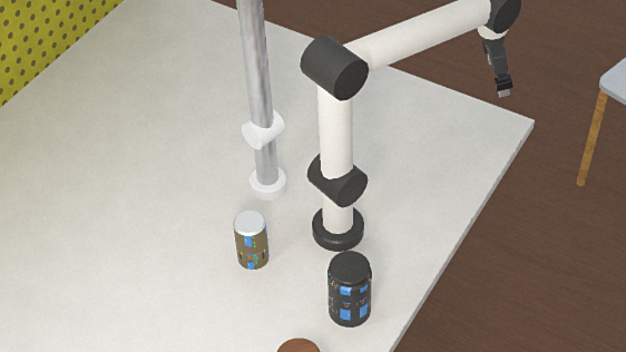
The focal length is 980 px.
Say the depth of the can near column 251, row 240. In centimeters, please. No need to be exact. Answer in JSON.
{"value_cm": 195}
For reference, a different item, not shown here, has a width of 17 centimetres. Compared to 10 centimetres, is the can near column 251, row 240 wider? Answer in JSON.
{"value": false}
